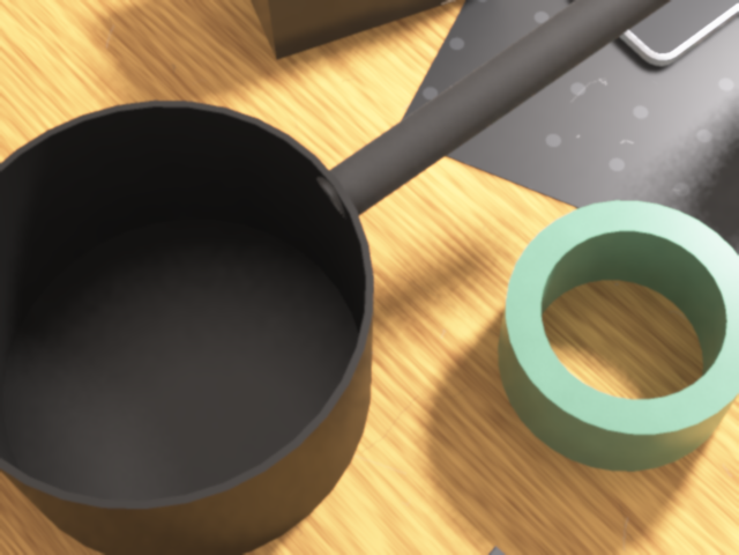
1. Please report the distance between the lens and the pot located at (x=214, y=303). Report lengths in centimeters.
The camera is separated from the pot located at (x=214, y=303) by 60.3cm.
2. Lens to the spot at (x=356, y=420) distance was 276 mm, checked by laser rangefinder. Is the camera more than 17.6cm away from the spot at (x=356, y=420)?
yep
